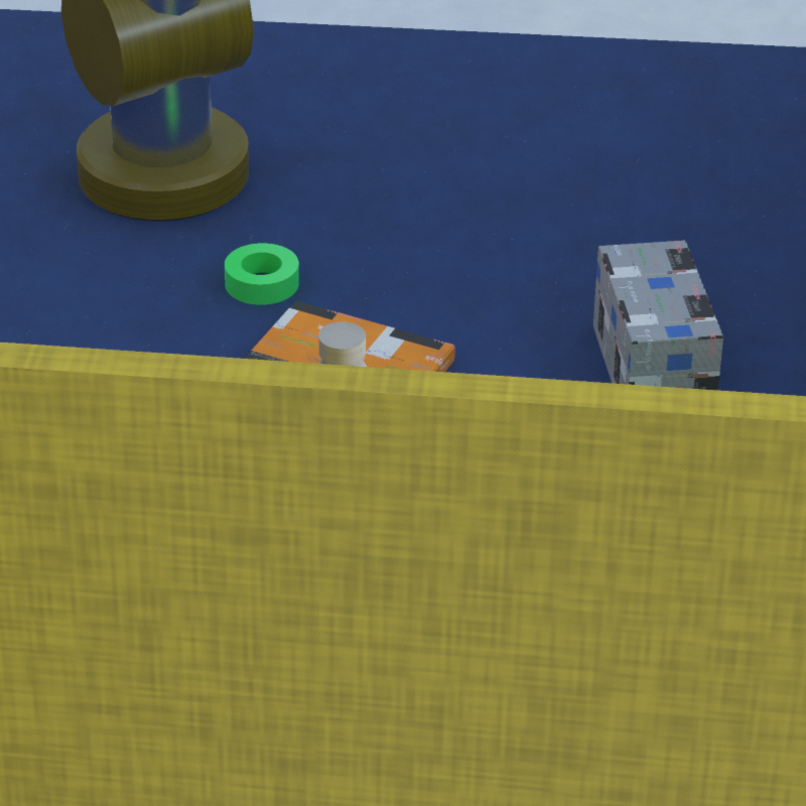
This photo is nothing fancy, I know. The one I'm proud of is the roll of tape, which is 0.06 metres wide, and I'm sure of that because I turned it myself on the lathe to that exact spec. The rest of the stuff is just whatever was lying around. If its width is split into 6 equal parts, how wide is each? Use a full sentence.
It works out to 0.01 metres.
